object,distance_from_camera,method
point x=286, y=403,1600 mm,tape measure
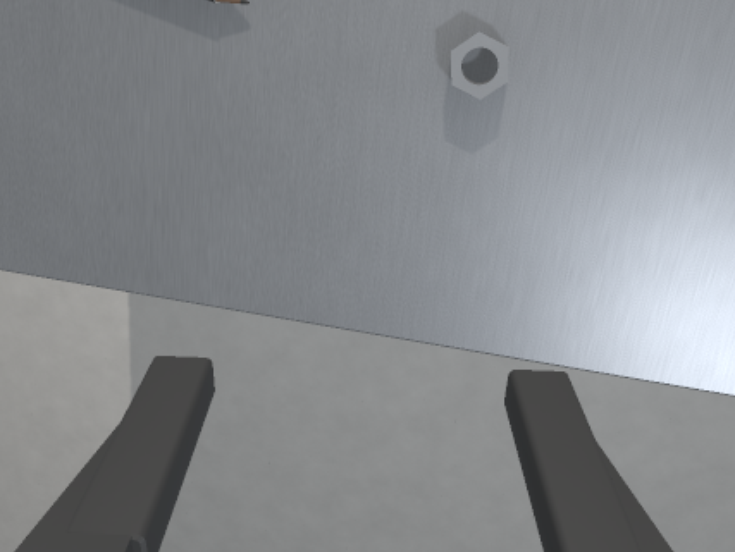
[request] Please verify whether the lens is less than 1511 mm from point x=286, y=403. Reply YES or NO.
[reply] NO
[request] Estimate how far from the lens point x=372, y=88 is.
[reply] 354 mm
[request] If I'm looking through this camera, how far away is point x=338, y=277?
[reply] 398 mm
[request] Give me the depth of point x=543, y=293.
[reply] 379 mm
